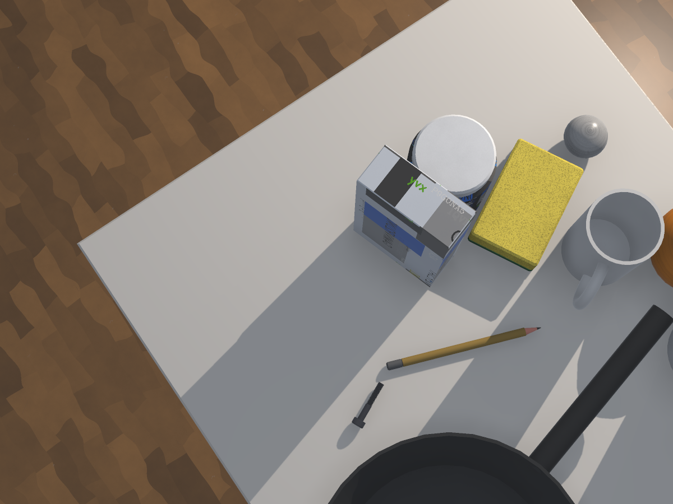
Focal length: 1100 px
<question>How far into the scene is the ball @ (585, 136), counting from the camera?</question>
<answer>99.1 cm</answer>
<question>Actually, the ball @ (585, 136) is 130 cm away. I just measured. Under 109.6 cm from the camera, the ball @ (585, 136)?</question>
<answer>No</answer>
